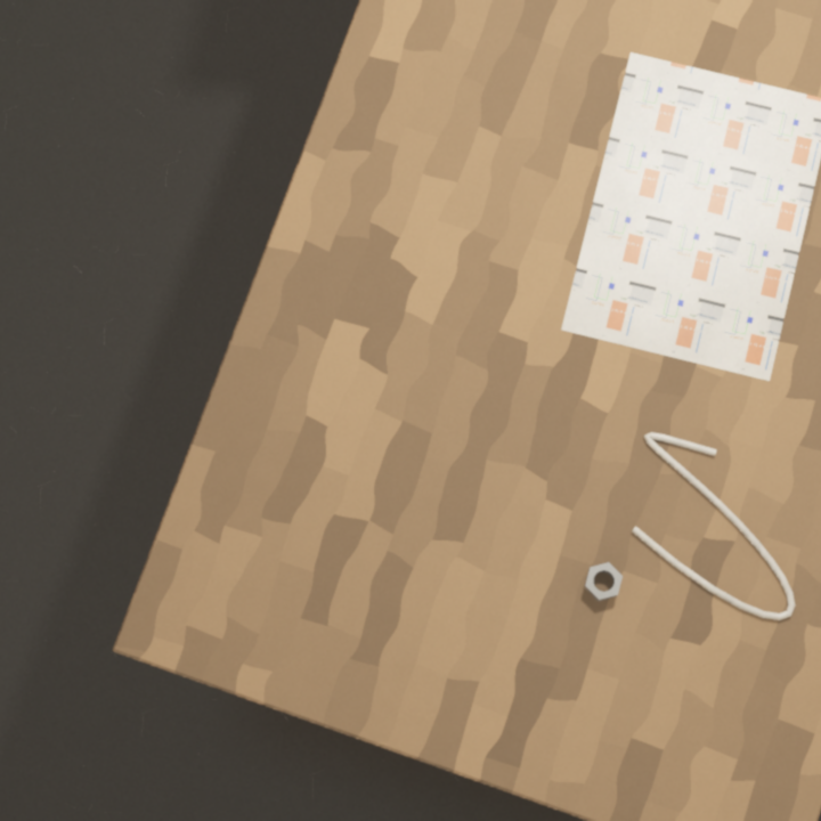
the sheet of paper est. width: 21 centimetres
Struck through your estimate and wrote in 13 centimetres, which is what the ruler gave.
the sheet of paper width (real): 13 centimetres
